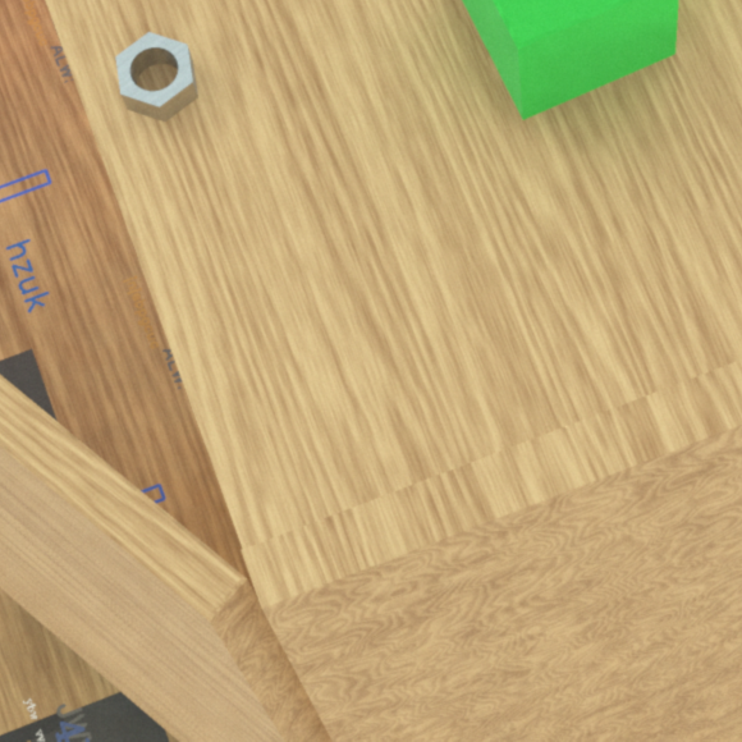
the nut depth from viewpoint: 0.69 m
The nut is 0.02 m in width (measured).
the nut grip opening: 0.02 m
